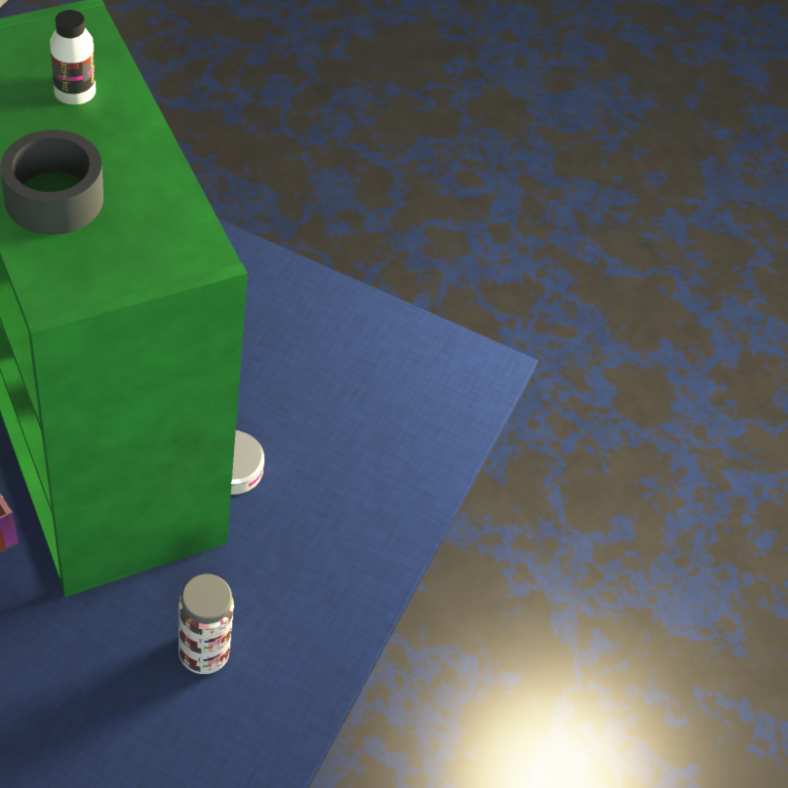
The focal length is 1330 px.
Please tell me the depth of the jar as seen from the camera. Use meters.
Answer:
1.49 meters
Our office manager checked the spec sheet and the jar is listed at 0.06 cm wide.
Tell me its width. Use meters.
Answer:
That 0.06 cm doesn't fit this picture. I'd estimate 0.06 meters.
